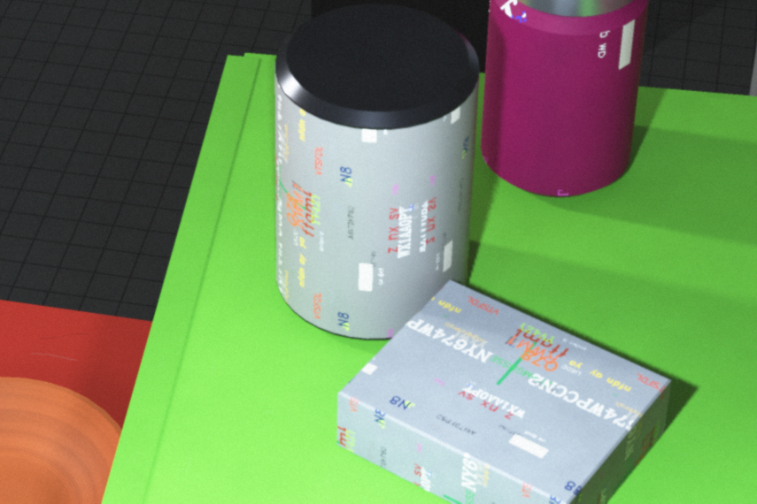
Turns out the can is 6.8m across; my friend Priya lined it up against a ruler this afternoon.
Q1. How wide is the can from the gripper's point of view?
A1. That 6.8m doesn't fit this picture. I'd estimate 0.072m.

